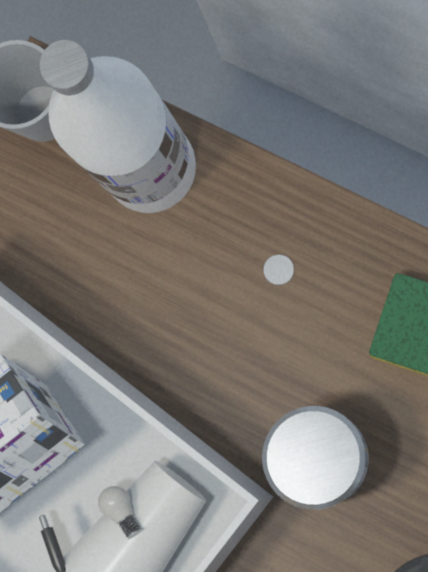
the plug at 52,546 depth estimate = 108.2 centimetres
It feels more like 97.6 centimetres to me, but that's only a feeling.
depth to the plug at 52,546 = 108.2 centimetres
